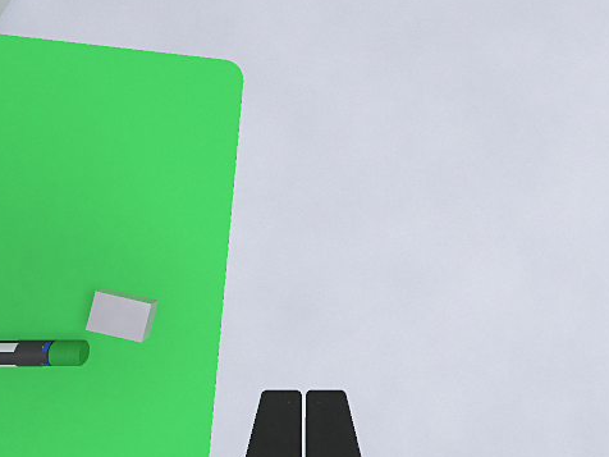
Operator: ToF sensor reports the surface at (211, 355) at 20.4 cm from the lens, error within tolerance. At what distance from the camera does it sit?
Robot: 20.4 cm
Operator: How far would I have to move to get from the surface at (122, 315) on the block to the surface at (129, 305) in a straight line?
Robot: 0.6 cm
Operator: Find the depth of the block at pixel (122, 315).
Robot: 19.1 cm
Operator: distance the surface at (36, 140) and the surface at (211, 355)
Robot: 14.2 cm
